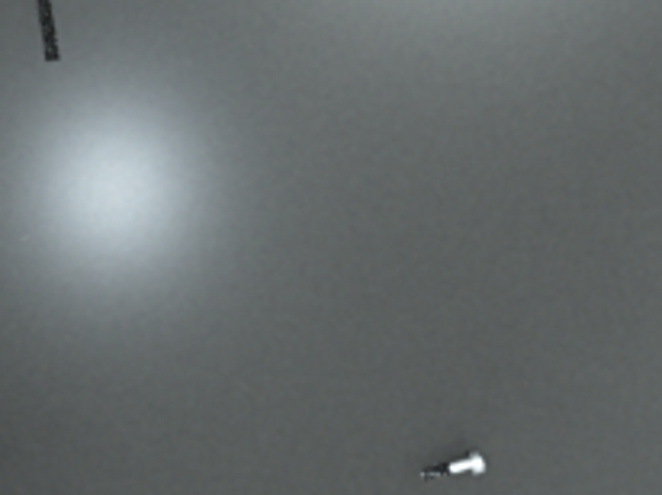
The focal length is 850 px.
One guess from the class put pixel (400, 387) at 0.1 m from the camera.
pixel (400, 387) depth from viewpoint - 0.26 m.
